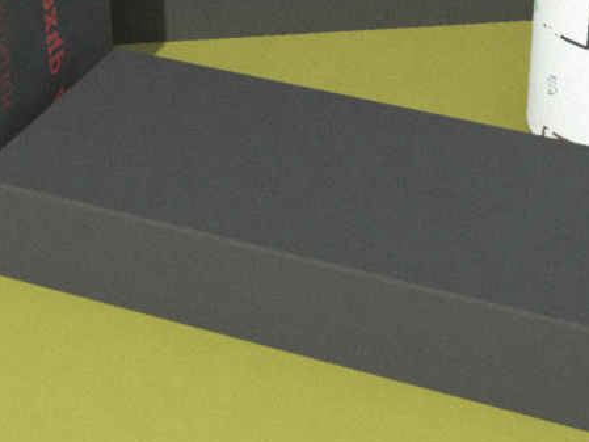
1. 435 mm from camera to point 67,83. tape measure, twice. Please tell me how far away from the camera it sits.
It's 435 mm away.
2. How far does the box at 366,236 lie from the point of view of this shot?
It's 361 mm away.
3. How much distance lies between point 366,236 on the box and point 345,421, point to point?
It comes to 38 mm.
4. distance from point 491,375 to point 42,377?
I get 92 mm.
